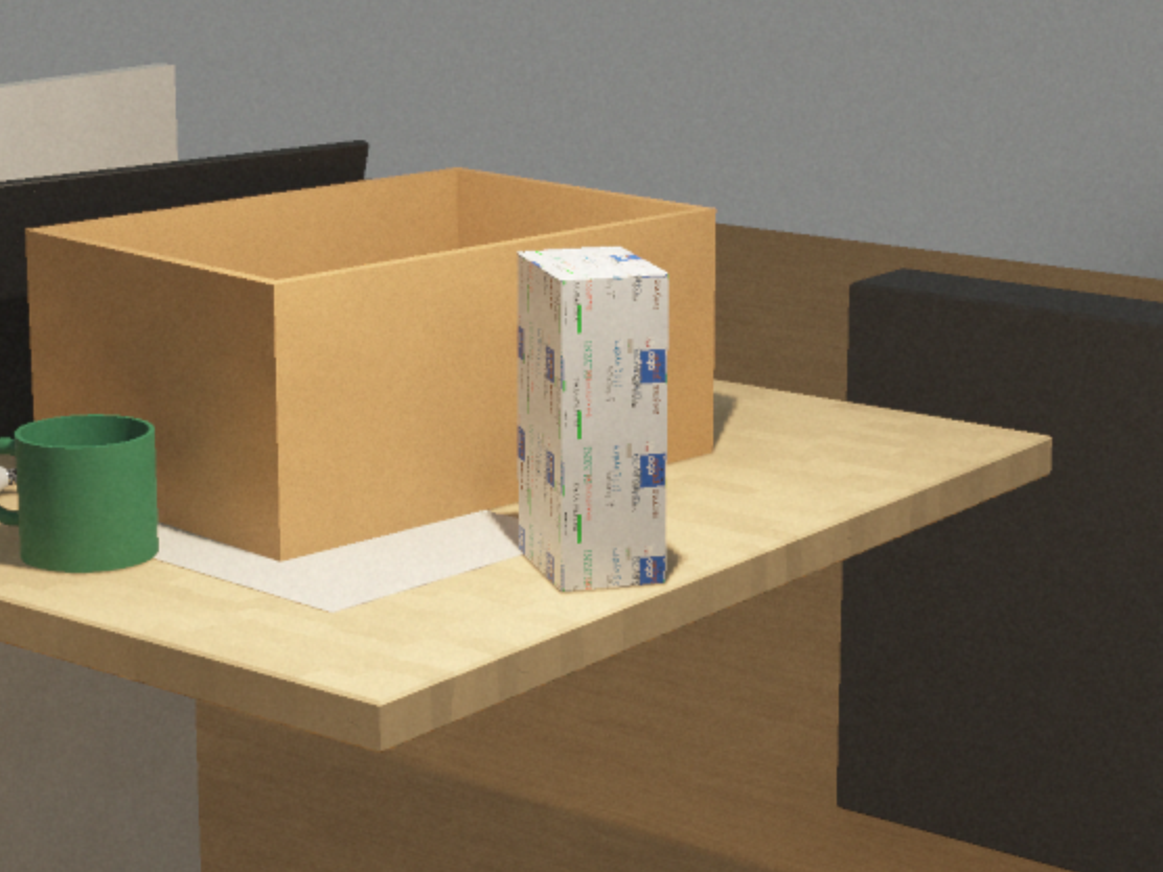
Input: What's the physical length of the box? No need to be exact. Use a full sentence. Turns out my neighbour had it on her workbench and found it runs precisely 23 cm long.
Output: The span of the box along its longest direction is 23 cm.
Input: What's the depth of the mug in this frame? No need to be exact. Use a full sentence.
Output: In camera coordinates, the mug has a depth of 192 cm.
